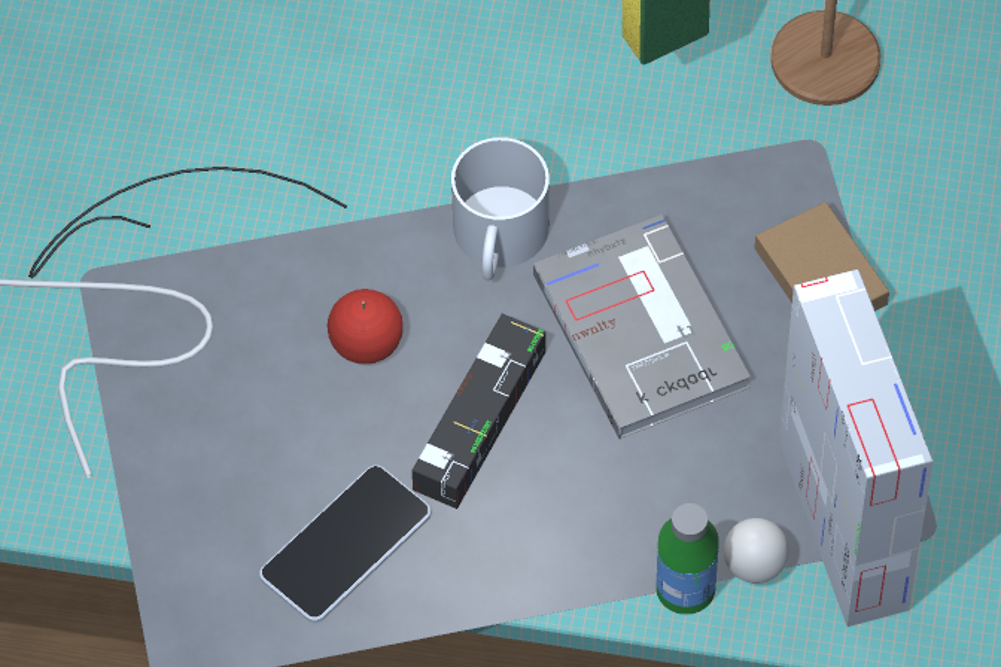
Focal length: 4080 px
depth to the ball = 3.5 m
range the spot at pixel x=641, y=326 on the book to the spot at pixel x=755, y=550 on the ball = 0.26 m
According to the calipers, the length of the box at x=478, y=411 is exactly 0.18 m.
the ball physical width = 0.05 m
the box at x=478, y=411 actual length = 0.18 m
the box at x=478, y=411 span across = 0.05 m
